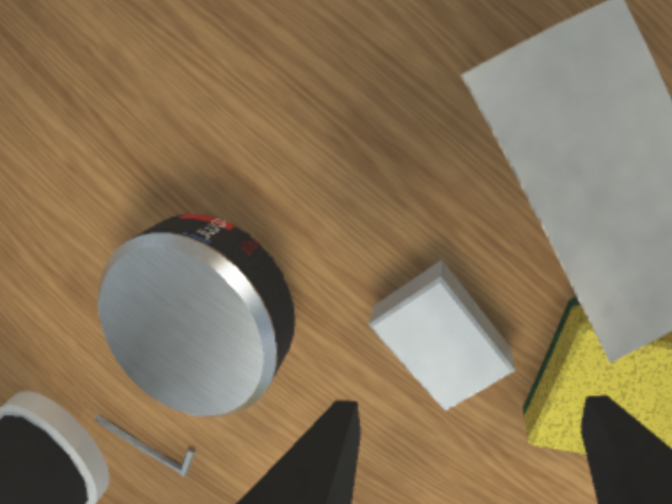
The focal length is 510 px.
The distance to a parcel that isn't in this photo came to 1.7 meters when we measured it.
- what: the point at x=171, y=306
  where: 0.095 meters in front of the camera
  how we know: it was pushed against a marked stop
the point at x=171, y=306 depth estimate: 0.095 meters
